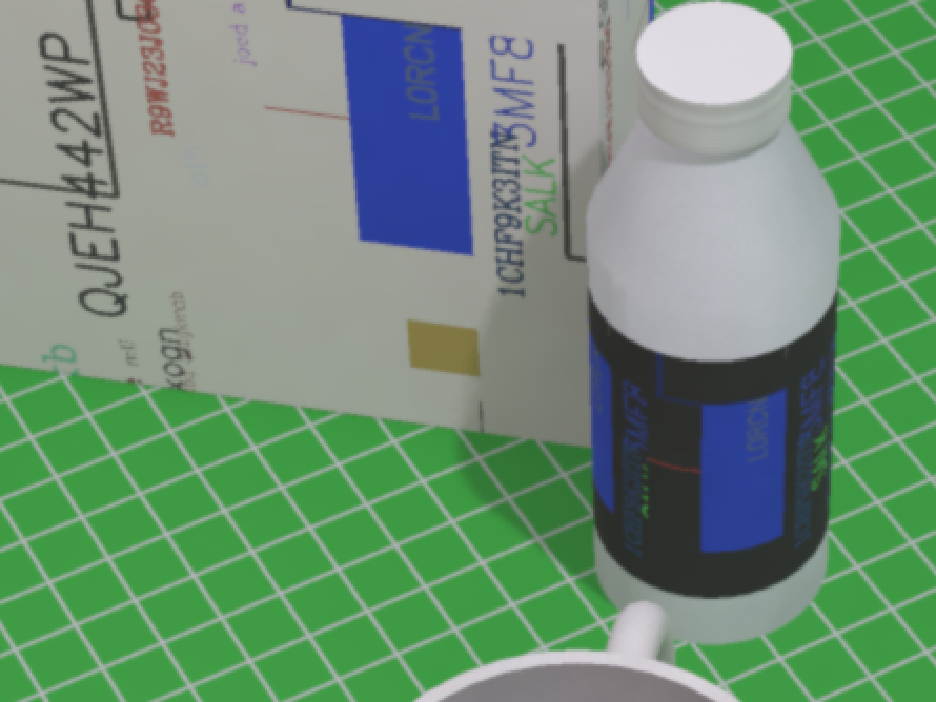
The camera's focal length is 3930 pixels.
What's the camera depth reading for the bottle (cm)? 78 centimetres.
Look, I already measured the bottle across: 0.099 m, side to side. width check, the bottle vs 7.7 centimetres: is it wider Yep.
